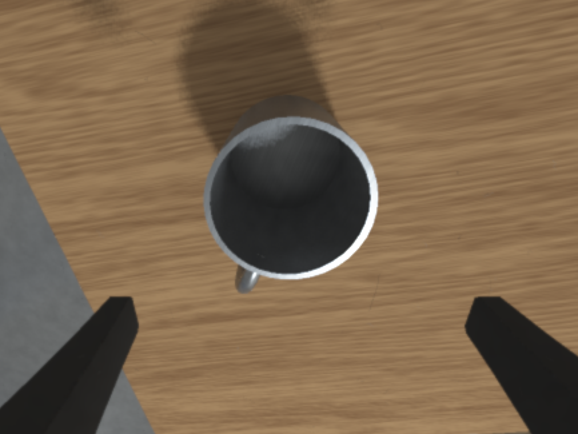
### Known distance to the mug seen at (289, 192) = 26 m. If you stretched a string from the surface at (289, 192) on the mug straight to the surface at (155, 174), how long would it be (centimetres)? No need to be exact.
Approx. 10 cm.

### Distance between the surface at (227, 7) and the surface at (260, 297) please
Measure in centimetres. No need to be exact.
Approx. 21 cm.

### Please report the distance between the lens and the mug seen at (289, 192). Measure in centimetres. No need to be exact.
I think there's been a mix-up: it looks like 26 cm, not 26 m.

